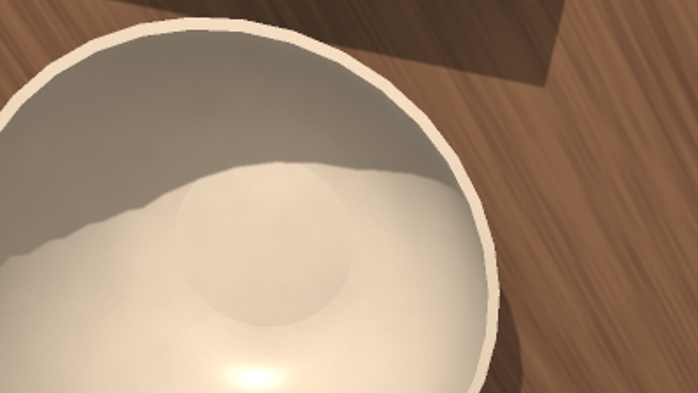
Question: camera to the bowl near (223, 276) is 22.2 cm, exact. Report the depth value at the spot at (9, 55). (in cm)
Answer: approx. 21.7 cm

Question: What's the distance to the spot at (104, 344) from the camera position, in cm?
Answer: approx. 21.5 cm

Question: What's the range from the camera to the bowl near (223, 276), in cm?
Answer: 22.2 cm

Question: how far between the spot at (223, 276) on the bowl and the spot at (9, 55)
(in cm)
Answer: approx. 7.7 cm

